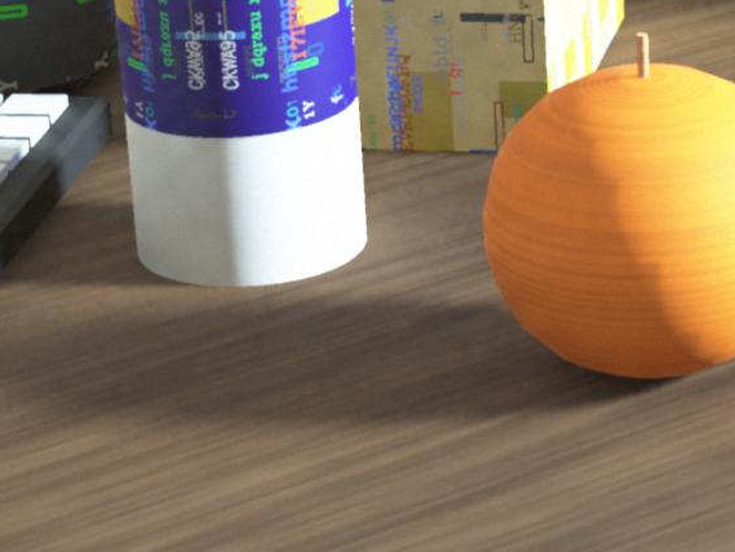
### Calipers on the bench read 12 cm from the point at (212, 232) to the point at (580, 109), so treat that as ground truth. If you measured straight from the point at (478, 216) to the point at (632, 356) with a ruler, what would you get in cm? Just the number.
13

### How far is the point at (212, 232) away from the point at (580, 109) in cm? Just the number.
12

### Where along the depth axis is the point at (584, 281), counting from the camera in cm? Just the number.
71.6

